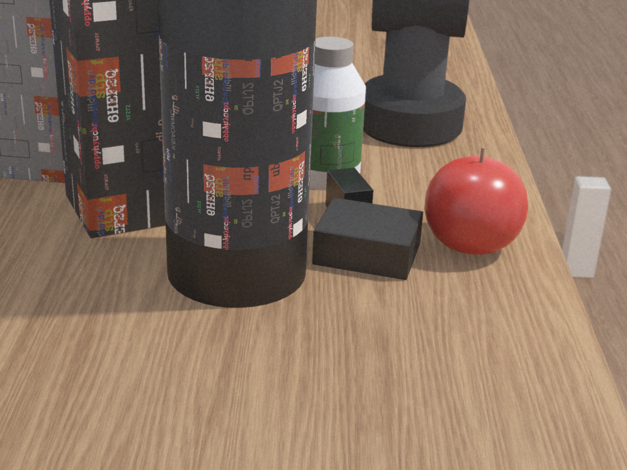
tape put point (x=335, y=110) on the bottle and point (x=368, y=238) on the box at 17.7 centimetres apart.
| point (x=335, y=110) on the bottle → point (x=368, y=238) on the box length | 17.7 centimetres |
